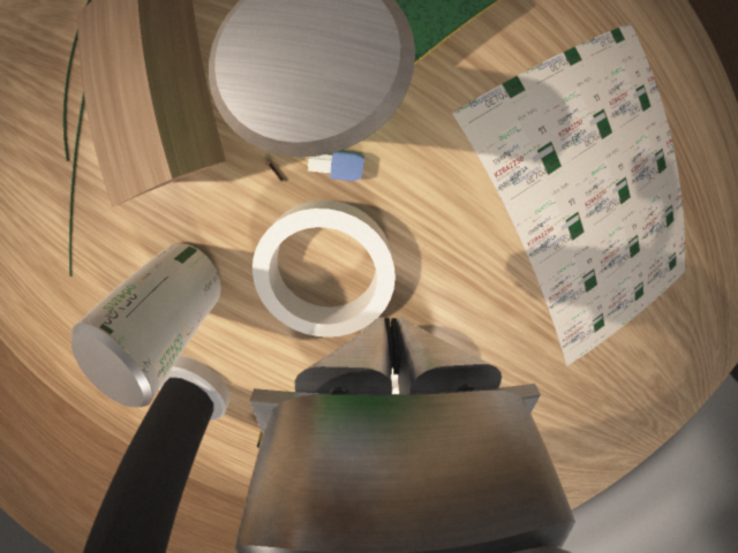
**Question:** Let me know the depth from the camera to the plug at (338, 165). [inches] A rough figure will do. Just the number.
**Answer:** 7

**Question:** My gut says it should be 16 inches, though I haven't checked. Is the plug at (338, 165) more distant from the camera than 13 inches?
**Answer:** no

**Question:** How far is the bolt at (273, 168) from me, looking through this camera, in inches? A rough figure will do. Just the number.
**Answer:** 8

